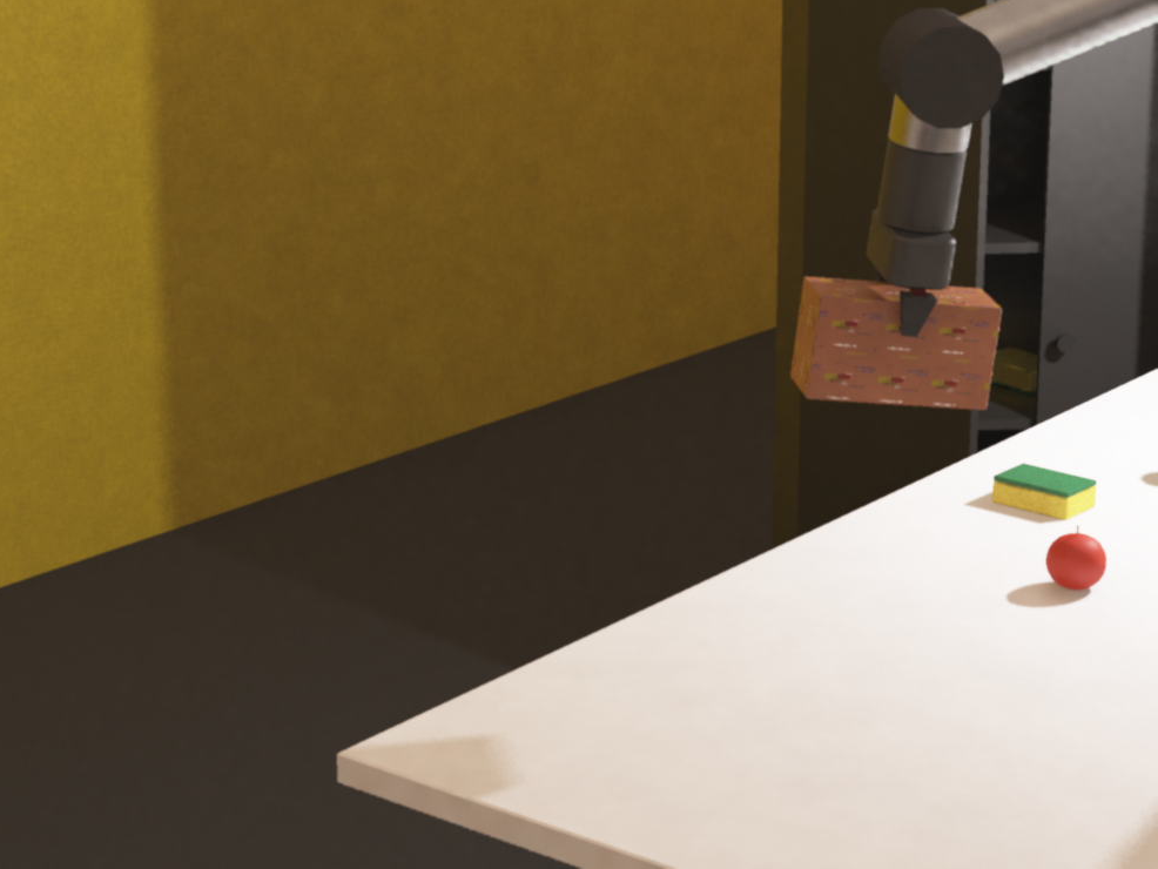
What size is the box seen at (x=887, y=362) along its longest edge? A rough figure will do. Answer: 18 centimetres
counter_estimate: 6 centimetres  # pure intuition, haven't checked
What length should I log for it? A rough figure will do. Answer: 18 centimetres
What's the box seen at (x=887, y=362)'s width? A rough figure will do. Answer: 11 centimetres
